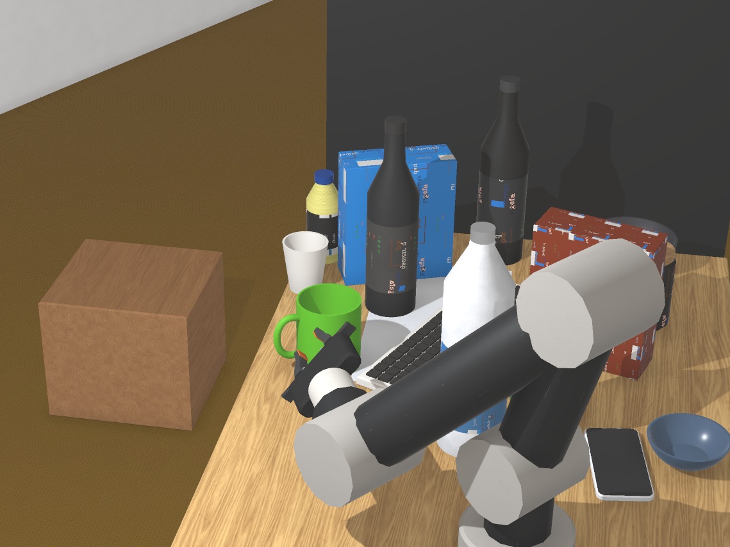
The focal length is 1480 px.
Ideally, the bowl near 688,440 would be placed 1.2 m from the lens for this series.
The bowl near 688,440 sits 1.93 m from the camera.
